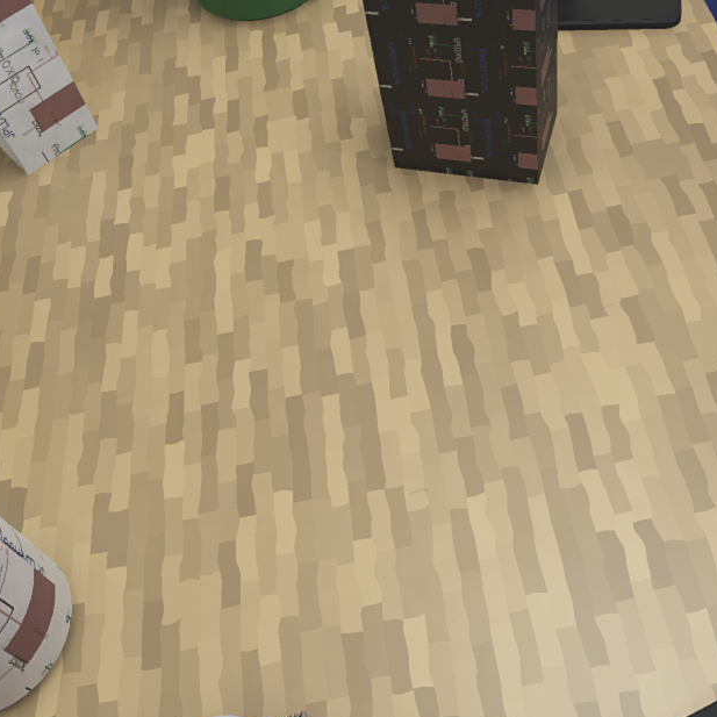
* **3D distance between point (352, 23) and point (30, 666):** 49 cm.
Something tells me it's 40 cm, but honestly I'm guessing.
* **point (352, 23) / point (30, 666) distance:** 49 cm.
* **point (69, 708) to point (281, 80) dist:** 44 cm.
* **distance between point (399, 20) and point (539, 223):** 15 cm.
